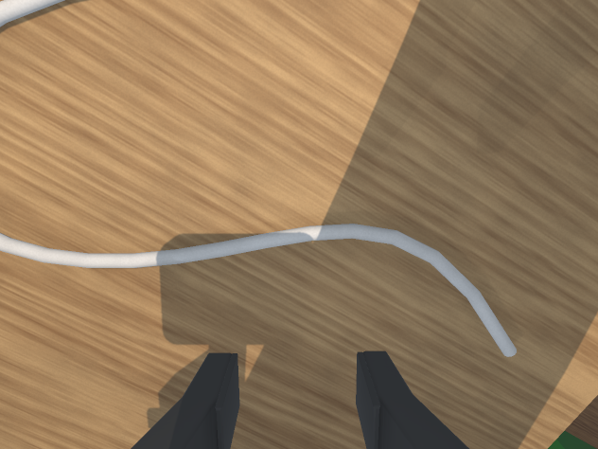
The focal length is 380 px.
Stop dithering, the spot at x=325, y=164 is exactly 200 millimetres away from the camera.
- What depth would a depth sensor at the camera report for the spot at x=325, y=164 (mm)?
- 200 millimetres
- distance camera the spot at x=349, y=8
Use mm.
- 181 millimetres
